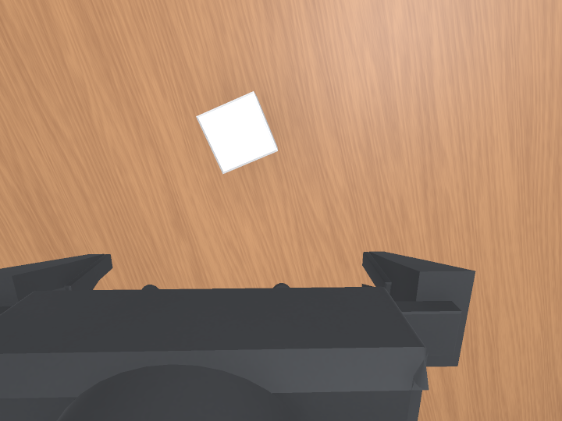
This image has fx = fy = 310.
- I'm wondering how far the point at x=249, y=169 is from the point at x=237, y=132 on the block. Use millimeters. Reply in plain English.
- It's about 38 mm.
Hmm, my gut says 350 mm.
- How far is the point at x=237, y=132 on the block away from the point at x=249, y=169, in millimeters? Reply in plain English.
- About 38 mm apart.
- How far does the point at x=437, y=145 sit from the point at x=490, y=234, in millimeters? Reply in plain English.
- Roughly 71 mm in a straight line.
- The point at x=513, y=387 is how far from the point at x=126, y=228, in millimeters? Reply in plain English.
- 302 mm
